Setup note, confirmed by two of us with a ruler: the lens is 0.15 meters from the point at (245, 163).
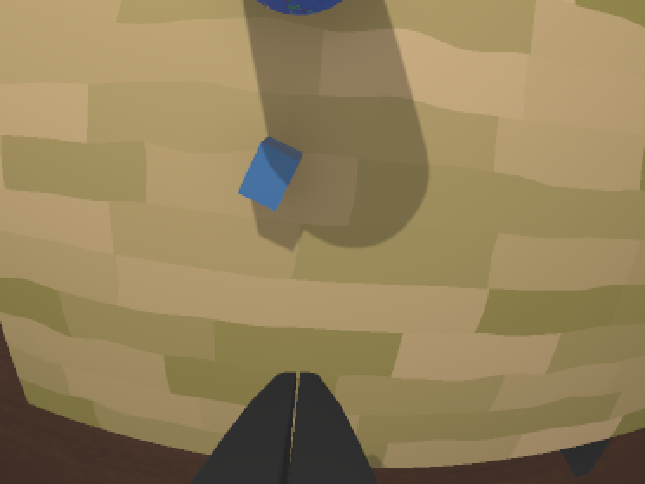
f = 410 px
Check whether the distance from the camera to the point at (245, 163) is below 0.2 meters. Yes
